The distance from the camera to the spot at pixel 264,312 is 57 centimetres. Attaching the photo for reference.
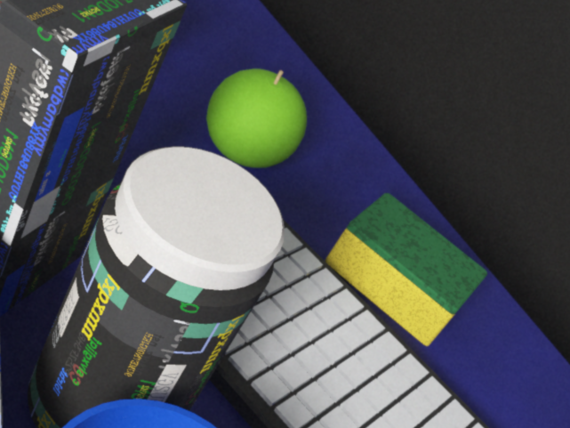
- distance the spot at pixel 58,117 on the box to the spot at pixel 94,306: 8 centimetres
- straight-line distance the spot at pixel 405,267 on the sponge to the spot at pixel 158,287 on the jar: 27 centimetres
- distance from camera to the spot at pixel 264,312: 57 centimetres
